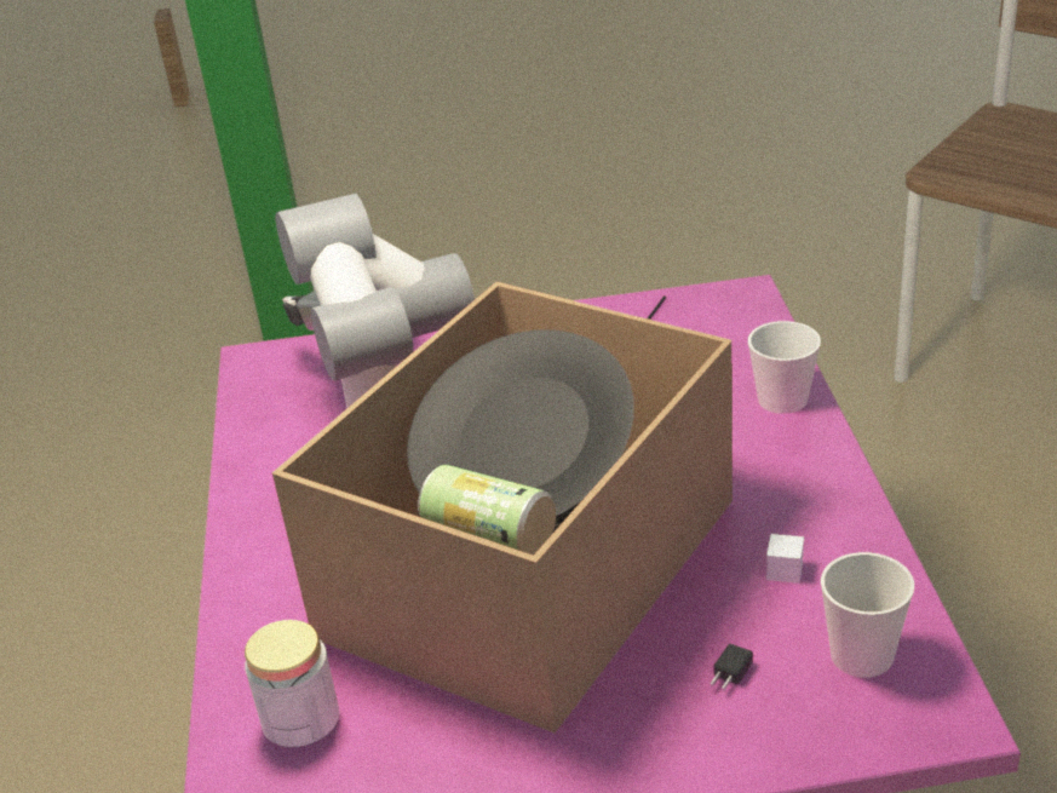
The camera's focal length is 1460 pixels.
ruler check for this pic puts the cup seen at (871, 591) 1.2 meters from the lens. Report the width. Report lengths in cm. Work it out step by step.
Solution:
Distance ~ 120.0 cm (your figure)
Opposite edges: (826, 620), (907, 609)
Apparent size = sqrt((907 - 826)**2 + (620 - 609)**2) = 82 px
Real size = distance * apparent size / focal length = 120.0 * 82 / 1460 = 6.7 cm
